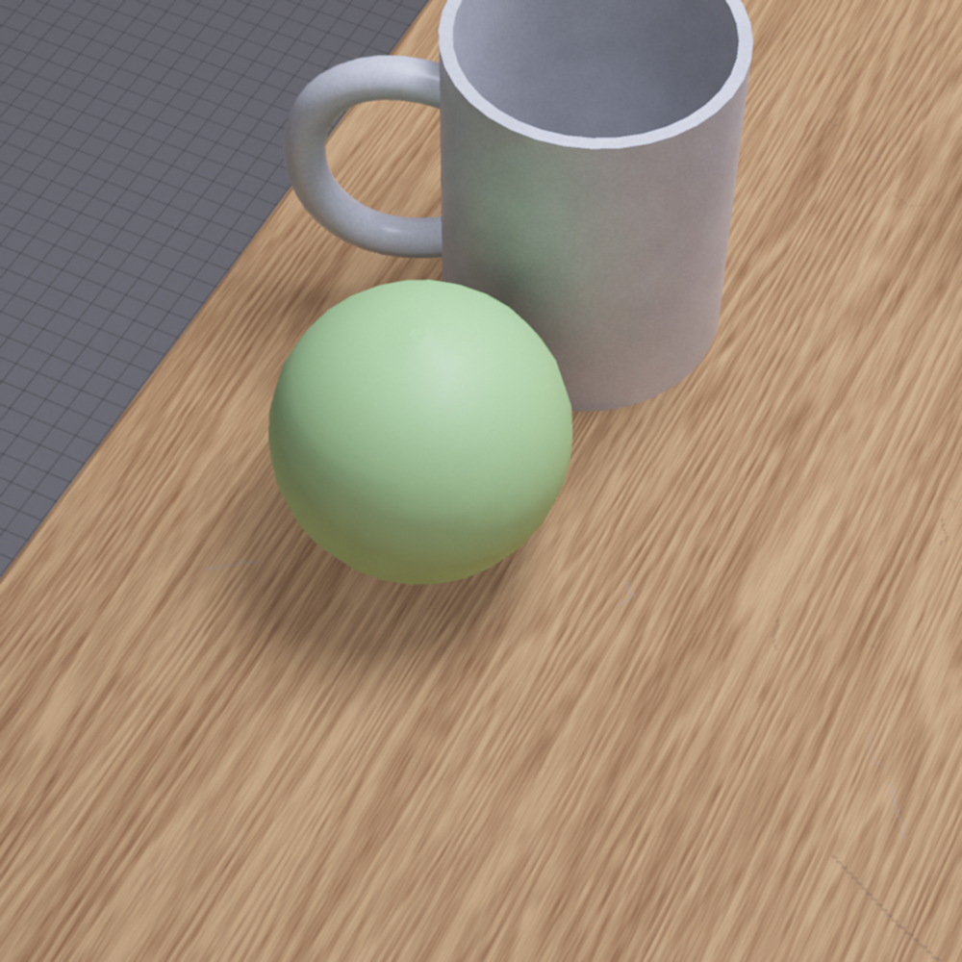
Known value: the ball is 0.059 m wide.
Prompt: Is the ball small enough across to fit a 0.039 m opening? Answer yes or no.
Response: No.

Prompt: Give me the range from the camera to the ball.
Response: 0.466 m.

